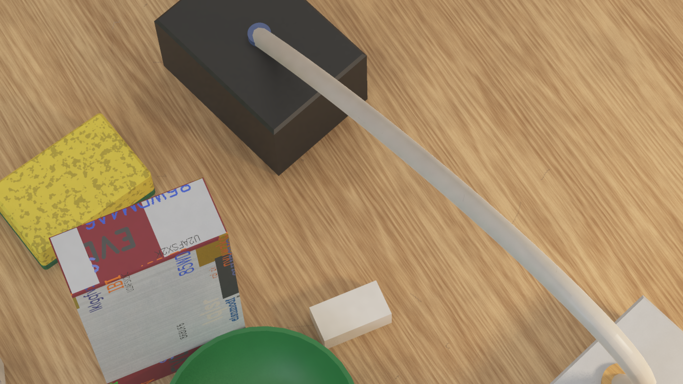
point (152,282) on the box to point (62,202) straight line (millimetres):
177
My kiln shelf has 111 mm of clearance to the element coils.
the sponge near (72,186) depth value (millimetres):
1268
